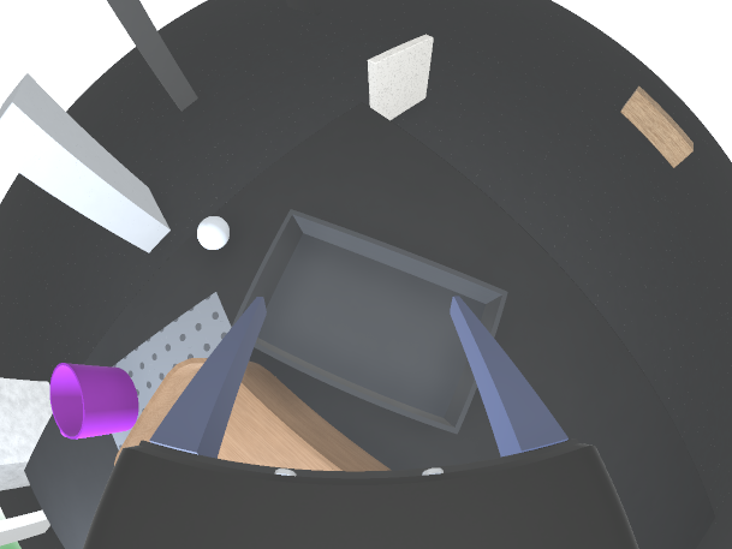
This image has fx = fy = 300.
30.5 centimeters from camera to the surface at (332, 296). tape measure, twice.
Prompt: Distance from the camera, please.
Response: The answer is 30.5 centimeters.

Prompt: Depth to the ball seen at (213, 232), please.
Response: Depth: 29.8 centimeters.

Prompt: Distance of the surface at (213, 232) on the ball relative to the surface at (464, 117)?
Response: I get 153 centimeters.

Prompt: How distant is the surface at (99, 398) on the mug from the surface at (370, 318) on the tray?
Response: 32.3 centimeters

